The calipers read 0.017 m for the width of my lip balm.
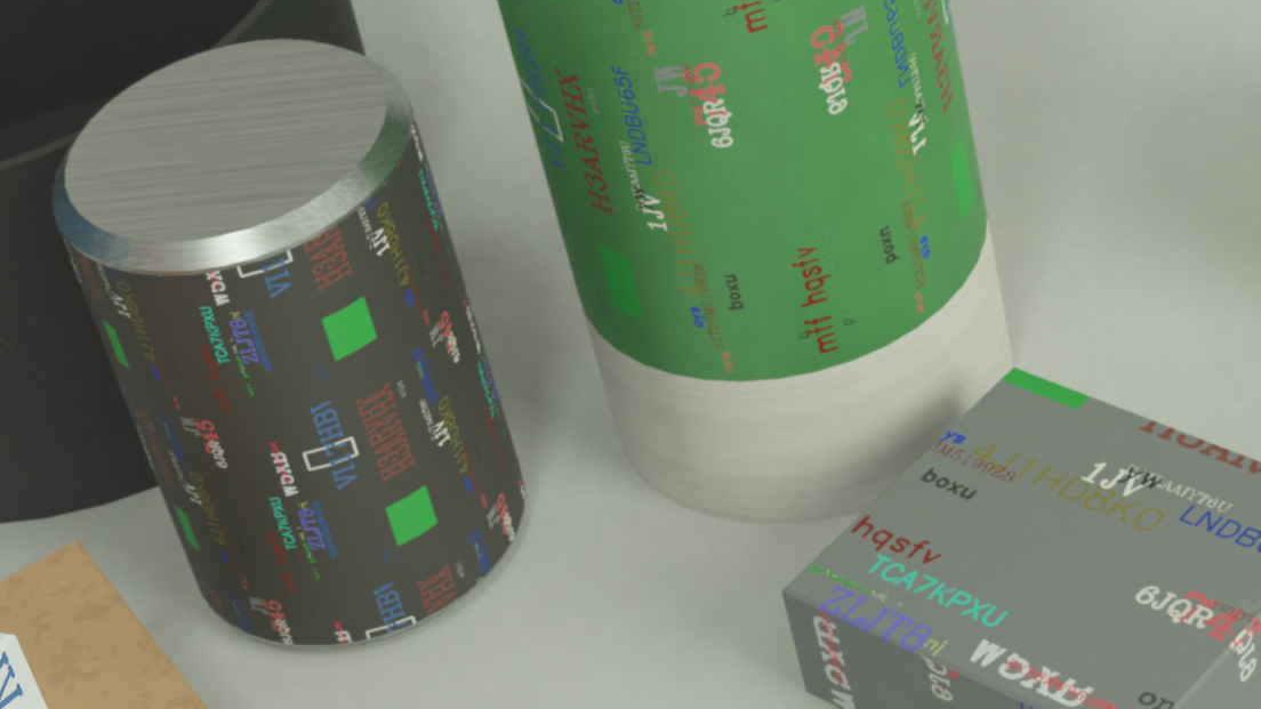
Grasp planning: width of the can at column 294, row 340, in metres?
0.072 m.
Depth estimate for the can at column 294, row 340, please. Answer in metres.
0.661 m.
